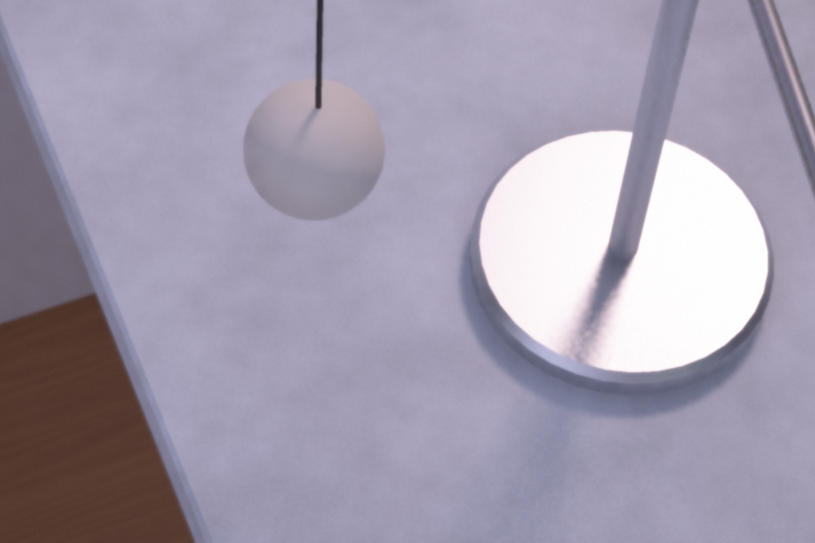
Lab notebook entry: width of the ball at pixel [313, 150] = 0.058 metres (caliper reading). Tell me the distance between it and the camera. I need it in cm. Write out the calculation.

True size = 5.8 cm (given)
Endpoints: (243, 149), (384, 149)
Size in the image = 384 − 243 = 141 px
Focal length ≈ 2150 px
Depth = focal length × true size / size in the image = 2150 × 5.8 / 141 = 88.4 cm
